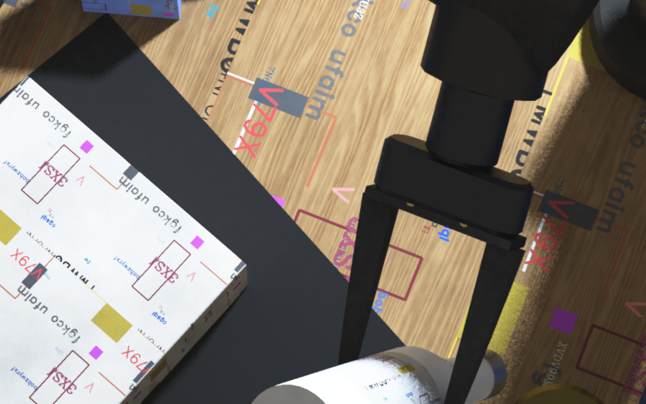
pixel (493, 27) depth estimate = 1.5 m
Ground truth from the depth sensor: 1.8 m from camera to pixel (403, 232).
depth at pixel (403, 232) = 1.8 m
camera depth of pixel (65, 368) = 1.7 m
